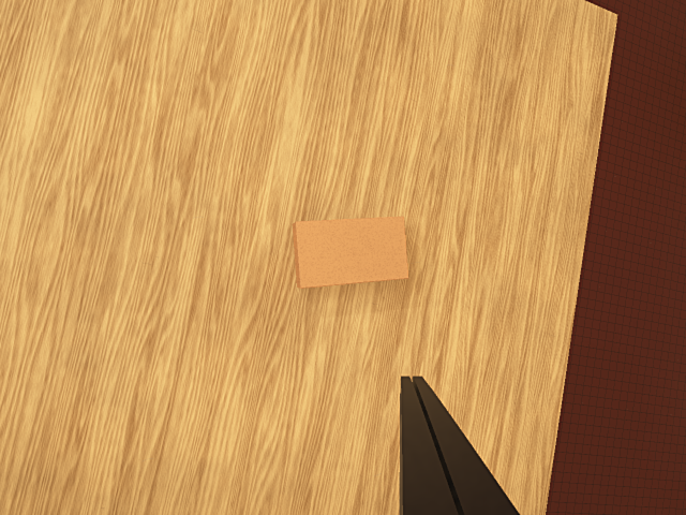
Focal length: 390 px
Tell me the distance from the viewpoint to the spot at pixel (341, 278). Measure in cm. 31 centimetres
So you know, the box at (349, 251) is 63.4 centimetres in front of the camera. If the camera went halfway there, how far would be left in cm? 31.7 centimetres
